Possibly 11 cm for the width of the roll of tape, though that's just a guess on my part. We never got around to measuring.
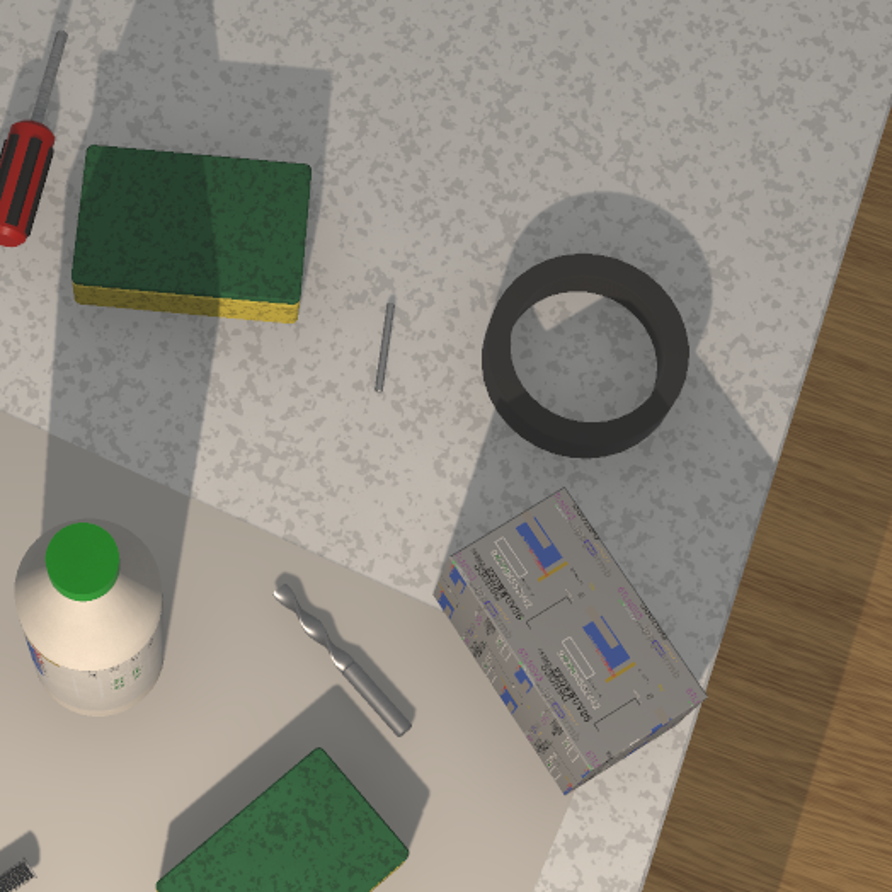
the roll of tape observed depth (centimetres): 120
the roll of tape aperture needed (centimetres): 10
